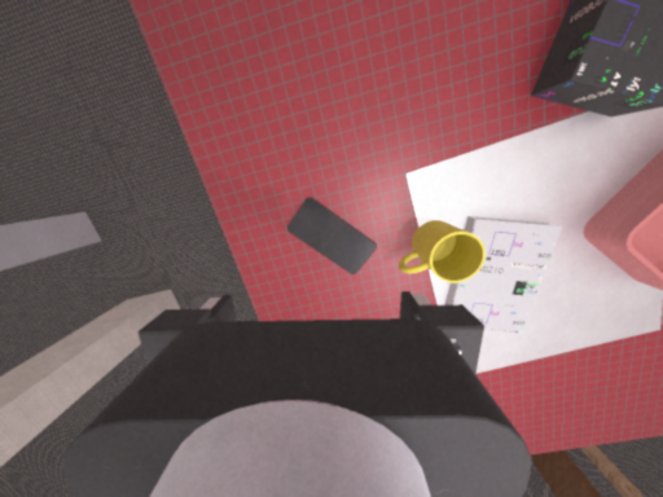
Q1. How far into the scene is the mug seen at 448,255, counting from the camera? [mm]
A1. About 403 mm

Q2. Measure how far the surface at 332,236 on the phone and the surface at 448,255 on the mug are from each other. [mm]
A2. About 198 mm

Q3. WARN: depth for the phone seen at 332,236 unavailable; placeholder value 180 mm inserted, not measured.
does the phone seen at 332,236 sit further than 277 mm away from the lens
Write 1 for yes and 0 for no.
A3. 1

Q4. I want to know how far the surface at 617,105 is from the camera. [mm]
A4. About 308 mm

